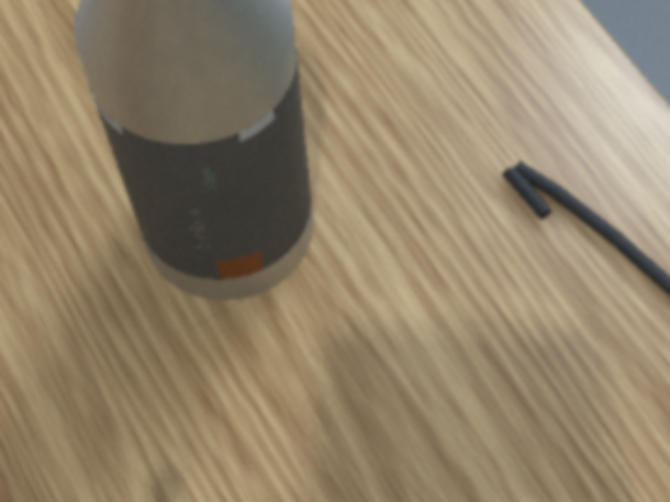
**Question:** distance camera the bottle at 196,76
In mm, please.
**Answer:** roughly 315 mm

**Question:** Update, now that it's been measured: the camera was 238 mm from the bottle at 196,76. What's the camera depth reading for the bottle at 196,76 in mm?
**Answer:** 238 mm

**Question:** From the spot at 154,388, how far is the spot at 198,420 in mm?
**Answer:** roughly 14 mm

